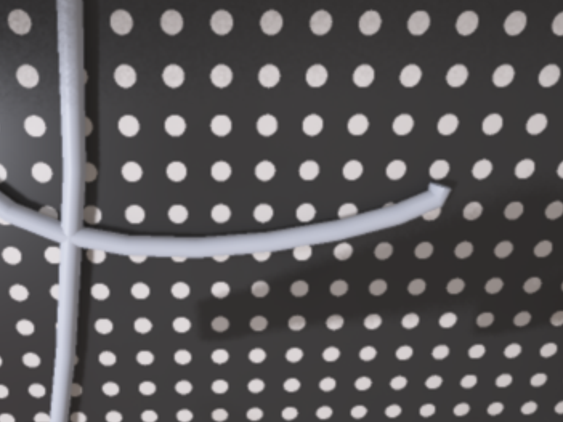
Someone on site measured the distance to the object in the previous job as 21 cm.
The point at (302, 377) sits 16 cm from the camera.
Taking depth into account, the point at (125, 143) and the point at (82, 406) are 10 cm apart.
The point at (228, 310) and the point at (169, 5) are 9 cm apart.
